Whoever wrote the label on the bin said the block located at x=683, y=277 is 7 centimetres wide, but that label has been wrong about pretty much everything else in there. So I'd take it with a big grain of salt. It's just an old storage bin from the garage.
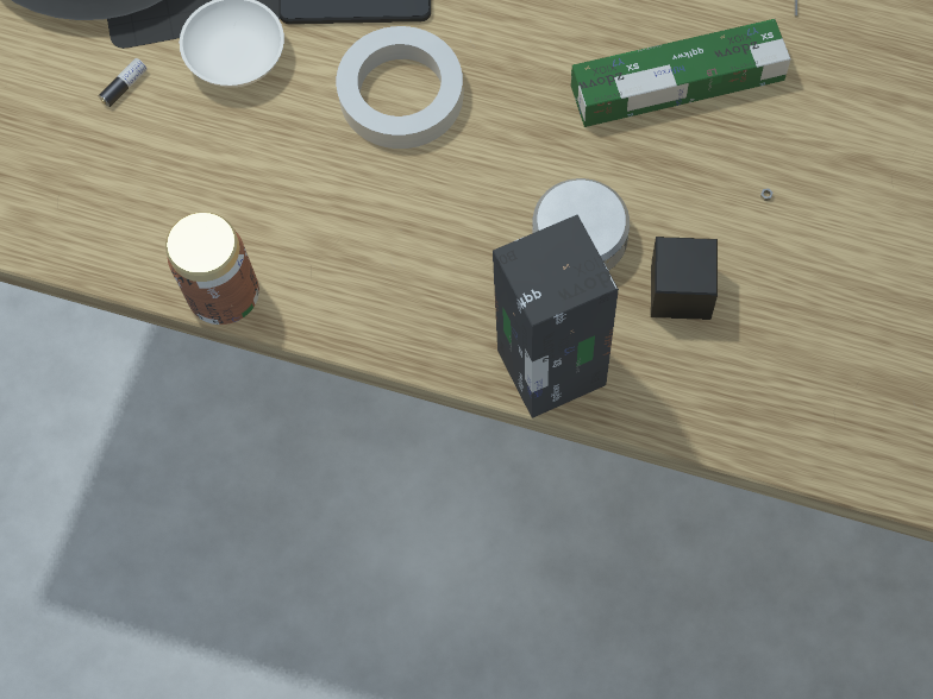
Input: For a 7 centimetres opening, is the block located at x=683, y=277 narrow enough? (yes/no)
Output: yes
